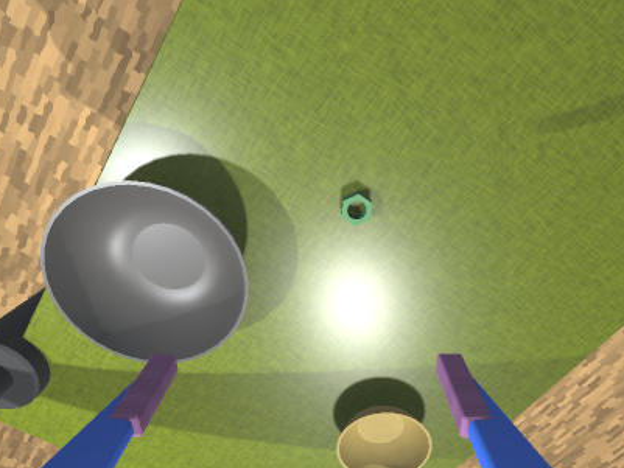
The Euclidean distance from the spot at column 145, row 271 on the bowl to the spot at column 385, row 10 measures 31 cm.
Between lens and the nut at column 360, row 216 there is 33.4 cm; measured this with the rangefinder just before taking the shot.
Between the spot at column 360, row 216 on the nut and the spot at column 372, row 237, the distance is 2.8 cm.
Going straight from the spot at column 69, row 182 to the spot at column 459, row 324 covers 118.8 cm.
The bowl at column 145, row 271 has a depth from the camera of 36.7 cm.
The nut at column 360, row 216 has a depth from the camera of 33.4 cm.
